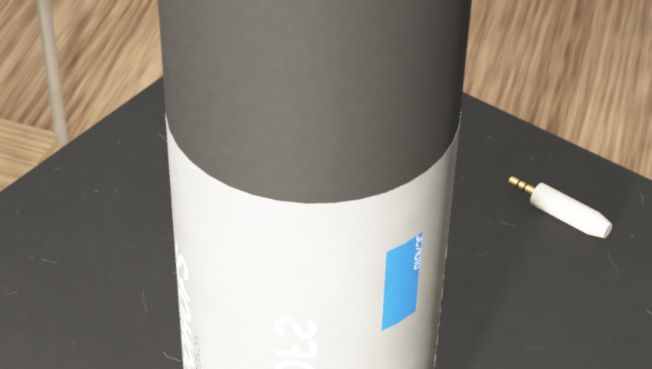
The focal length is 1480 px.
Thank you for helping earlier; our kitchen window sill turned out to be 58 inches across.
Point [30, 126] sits 45.2 inches from the camera.
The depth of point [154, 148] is 26.1 inches.
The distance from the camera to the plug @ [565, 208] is 24.6 inches.
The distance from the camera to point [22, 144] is 44.5 inches.
